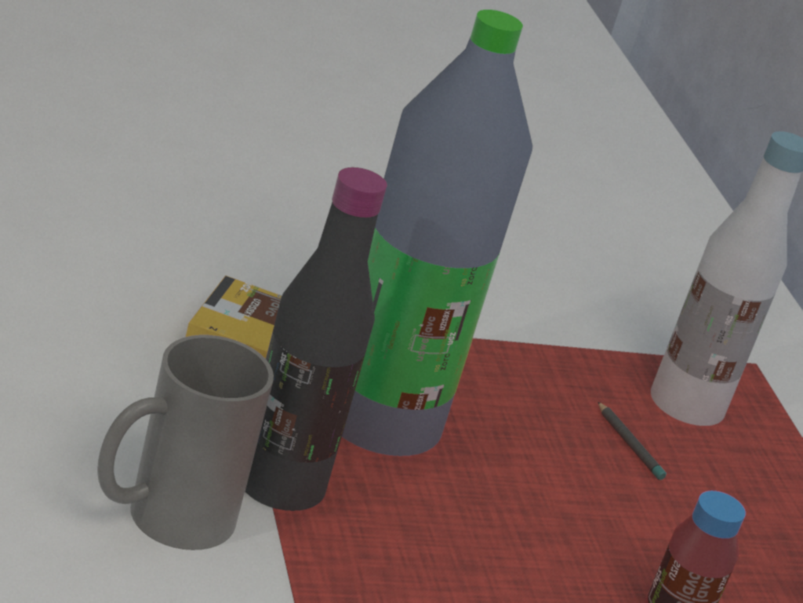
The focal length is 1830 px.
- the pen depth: 133.9 centimeters.
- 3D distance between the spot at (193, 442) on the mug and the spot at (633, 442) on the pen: 38.7 centimeters.
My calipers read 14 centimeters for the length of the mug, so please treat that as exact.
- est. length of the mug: 14 centimeters.
